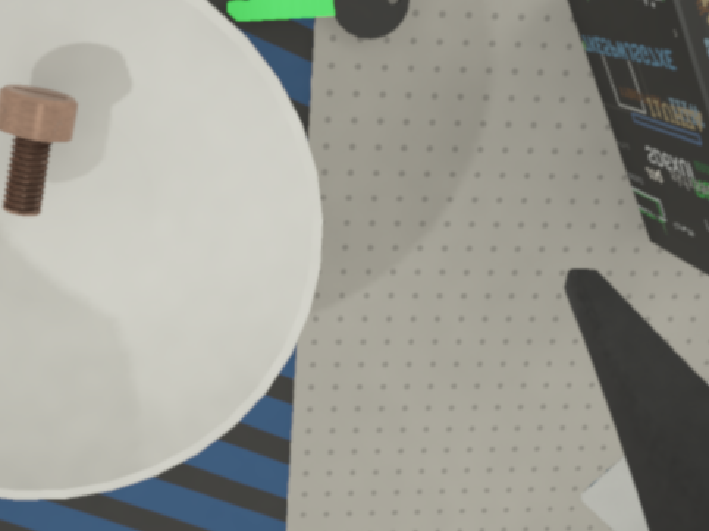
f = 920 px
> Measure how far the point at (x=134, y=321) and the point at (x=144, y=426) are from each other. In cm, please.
3.5 cm
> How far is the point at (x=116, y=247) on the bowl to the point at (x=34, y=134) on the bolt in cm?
5.2 cm
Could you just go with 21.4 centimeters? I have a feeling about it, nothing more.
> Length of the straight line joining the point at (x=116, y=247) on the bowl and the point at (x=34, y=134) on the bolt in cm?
5.2 cm
